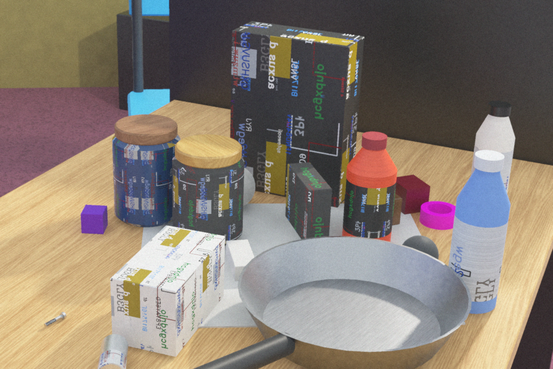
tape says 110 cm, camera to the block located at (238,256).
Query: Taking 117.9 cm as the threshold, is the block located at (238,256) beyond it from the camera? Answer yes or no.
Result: no
